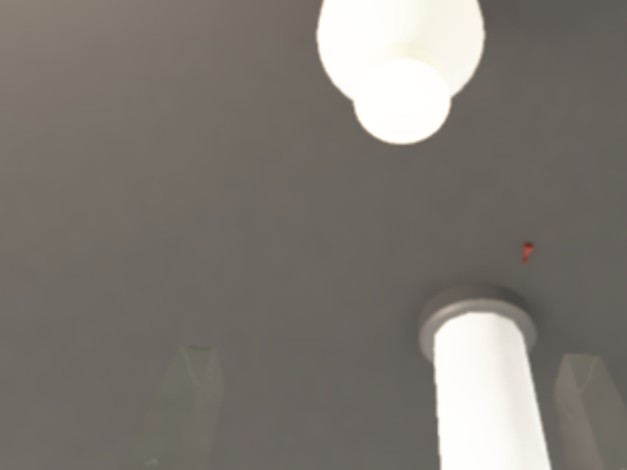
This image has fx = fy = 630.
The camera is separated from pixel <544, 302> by 47 centimetres.
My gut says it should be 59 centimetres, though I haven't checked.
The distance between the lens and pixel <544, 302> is 47 centimetres.
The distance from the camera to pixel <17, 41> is 37 centimetres.
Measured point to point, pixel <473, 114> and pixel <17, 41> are 27 centimetres apart.
